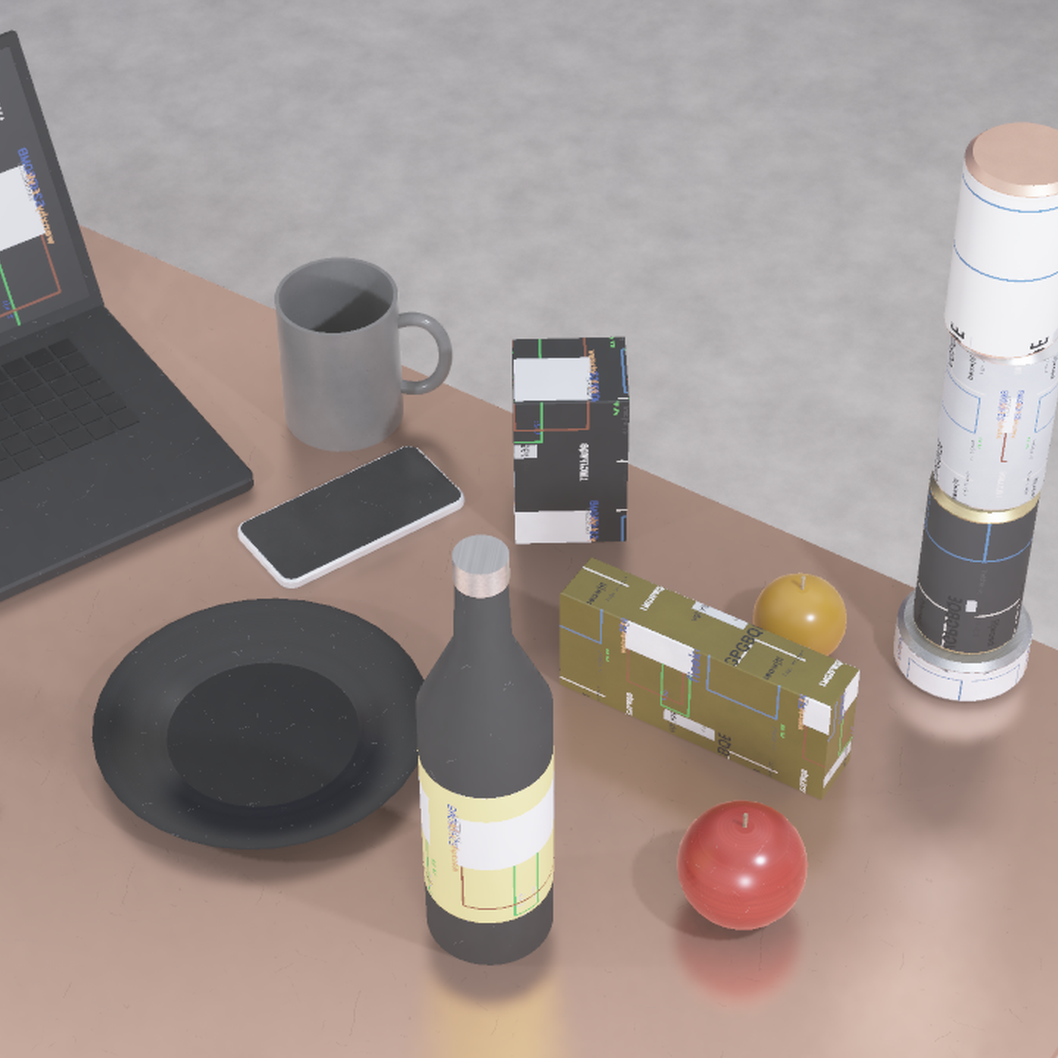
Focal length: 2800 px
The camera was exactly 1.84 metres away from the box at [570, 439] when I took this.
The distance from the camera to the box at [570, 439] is 1.84 metres.
